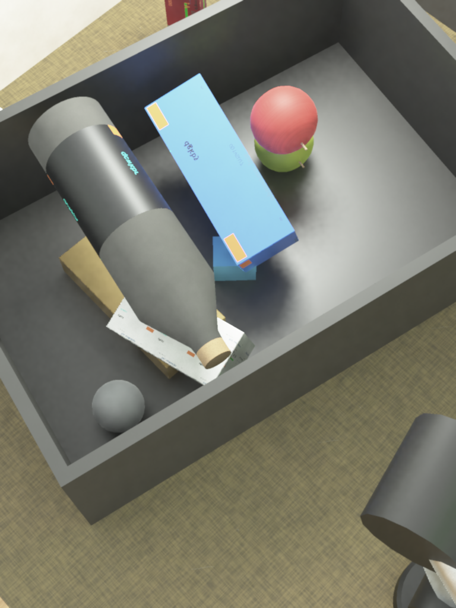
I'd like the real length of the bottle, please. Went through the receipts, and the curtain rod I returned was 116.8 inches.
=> 12.5 inches
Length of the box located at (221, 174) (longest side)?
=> 8.5 inches
